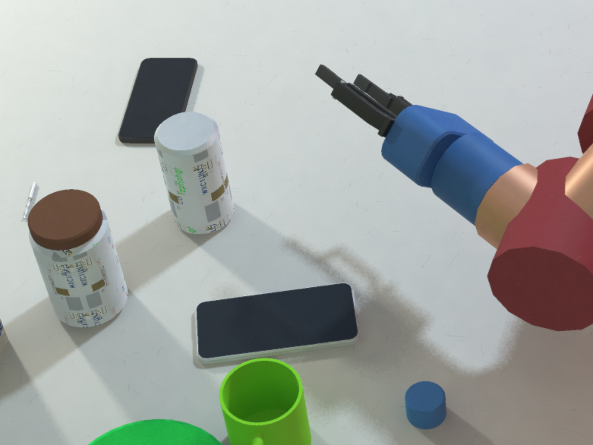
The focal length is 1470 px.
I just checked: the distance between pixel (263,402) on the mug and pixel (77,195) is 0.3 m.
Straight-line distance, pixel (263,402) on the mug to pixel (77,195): 0.3 m.
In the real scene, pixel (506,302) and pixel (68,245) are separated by 0.5 m, point to point.
